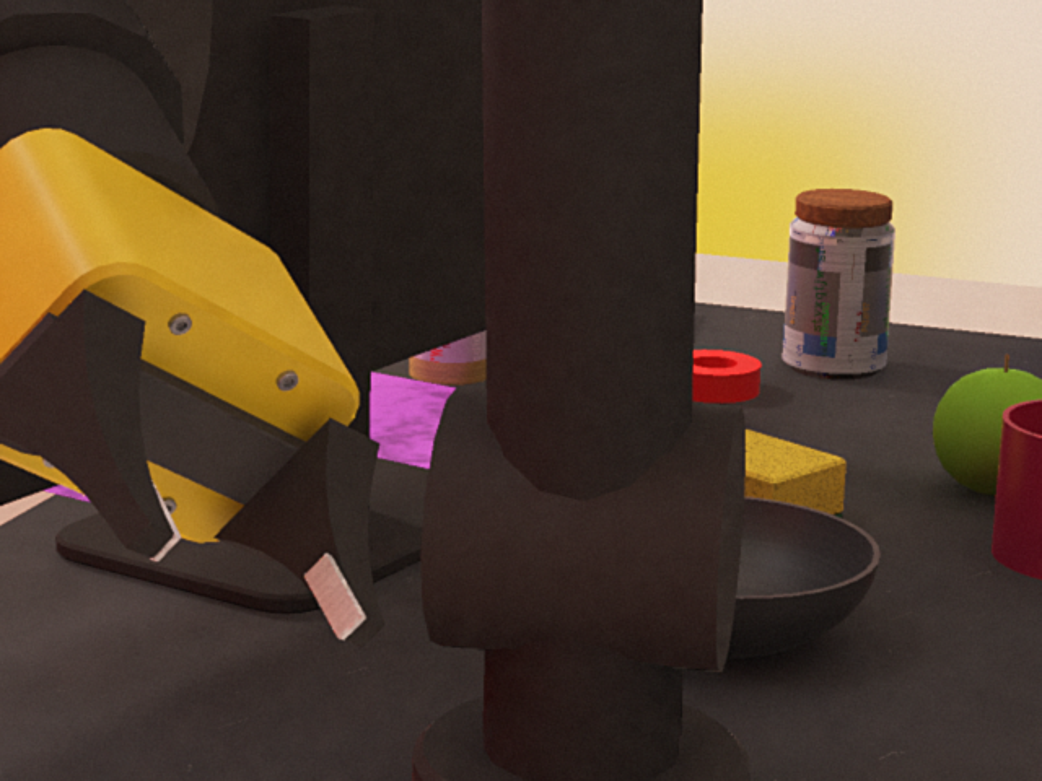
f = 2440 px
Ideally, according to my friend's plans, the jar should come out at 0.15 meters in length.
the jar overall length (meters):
0.13
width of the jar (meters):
0.07
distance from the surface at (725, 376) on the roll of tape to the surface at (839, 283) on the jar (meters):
0.11
